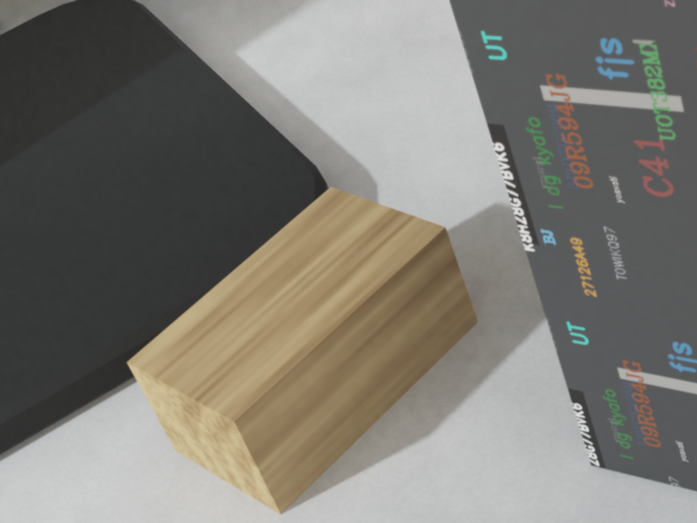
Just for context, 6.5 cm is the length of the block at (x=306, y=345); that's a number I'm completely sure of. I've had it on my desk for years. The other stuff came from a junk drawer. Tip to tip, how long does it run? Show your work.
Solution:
Actual size = 6.5 cm (from the question)
So the length is 6.5 cm.
